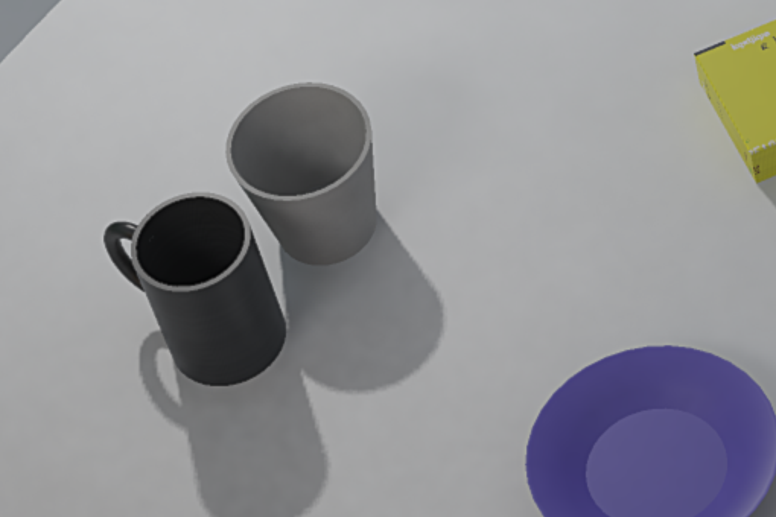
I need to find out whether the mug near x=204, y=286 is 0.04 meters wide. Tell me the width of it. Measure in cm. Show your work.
Distance ≈ 218.0 cm
Edges: (154, 312), (263, 266)
Apparent size = √((263 - 154)² + (312 - 266)²) = 118 px
Focal length ≈ 3850 px
Actual size = distance · apparent size / focal length = 218.0 · 118 / 3850 = 6.7 cm
